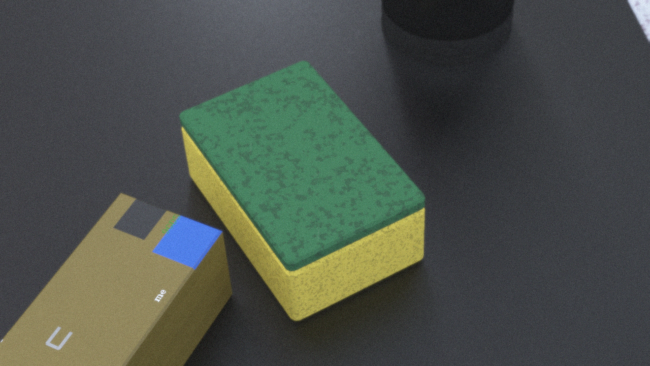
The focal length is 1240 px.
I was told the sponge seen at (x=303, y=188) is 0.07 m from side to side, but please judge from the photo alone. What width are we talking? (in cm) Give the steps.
Distance from the camera ~ 47.6 cm
Opposite edges: (232, 234), (372, 135)
Apparent size = sqrt((372 - 232)**2 + (234 - 135)**2) = 171 px
True size = distance from the camera * apparent size / focal length = 47.6 * 171 / 1240 = 6.6 cm
